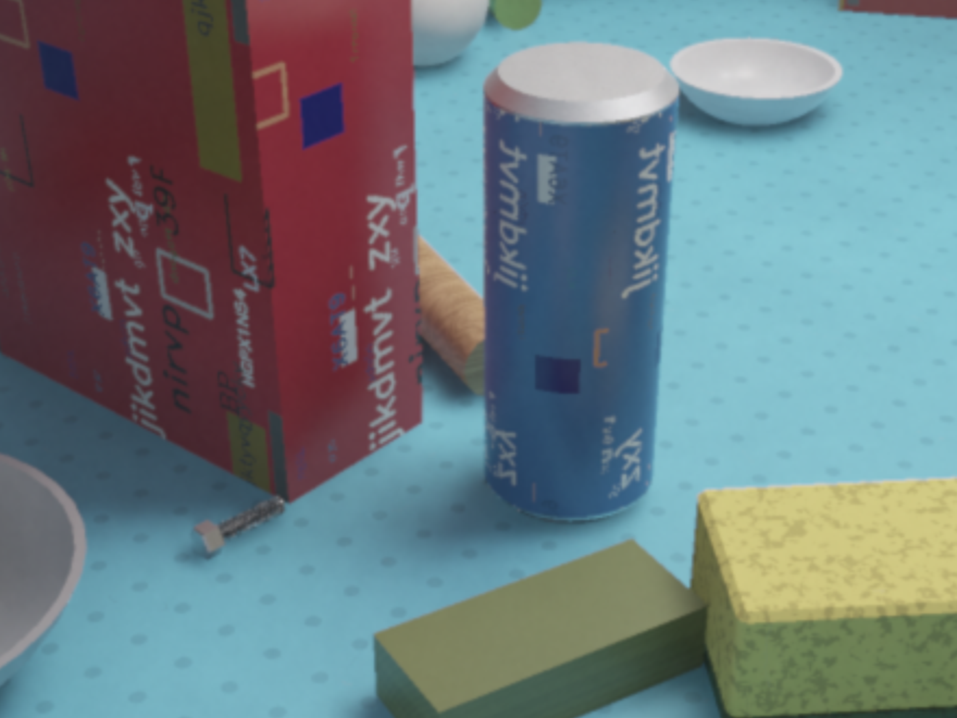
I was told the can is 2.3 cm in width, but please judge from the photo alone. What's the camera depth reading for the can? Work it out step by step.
Physical span ≈ 5.1 cm
Endpoints: (483, 283), (664, 283)
Apparent span = 664 − 483 = 181 px
Focal length ≈ 1620 px
Distance from the camera = focal length × physical span / apparent span = 1620 × 5.1 / 181 = 45.6 cm
